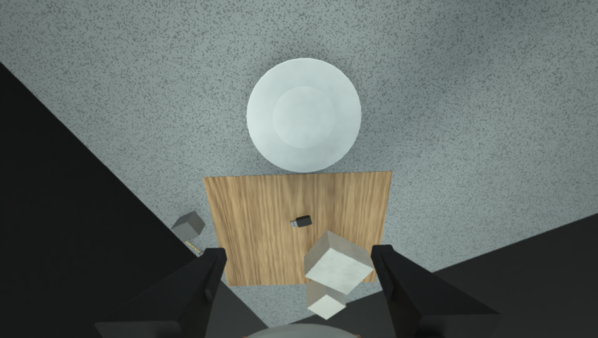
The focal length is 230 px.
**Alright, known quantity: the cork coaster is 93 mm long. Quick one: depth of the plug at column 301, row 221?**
The plug at column 301, row 221 sits about 425 mm away.

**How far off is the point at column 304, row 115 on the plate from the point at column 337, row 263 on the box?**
Close to 267 mm.

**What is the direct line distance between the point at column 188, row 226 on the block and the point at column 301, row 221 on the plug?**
It's about 196 mm.

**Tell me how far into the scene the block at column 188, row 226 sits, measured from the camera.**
It's roughly 398 mm from the lens.

